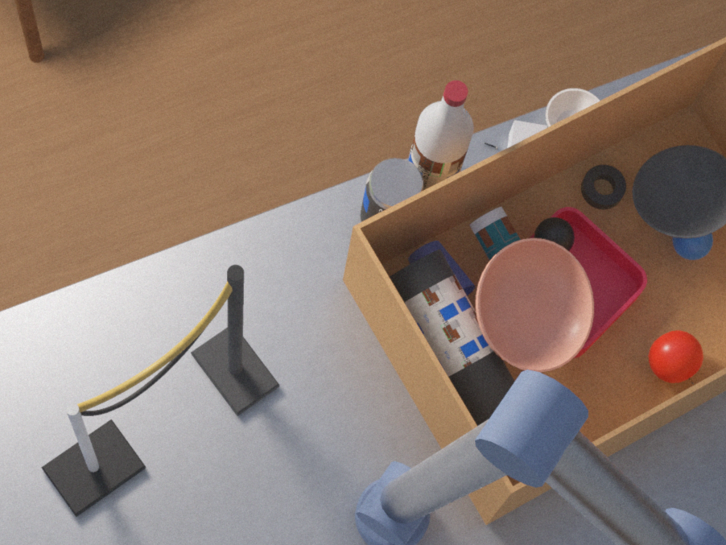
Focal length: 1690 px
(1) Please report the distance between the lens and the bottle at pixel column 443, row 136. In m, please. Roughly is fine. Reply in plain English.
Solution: That's 2.3m.
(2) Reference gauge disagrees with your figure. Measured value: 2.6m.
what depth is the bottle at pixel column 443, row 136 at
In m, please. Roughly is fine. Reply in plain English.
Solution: The answer is 2.6m.
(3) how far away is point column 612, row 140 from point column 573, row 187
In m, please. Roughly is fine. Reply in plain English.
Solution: 0.1m
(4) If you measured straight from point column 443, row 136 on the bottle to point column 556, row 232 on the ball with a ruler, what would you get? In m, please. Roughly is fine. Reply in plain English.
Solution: It comes to 0.3m.
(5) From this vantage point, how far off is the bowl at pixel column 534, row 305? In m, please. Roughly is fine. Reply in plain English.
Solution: It's 2.7m away.
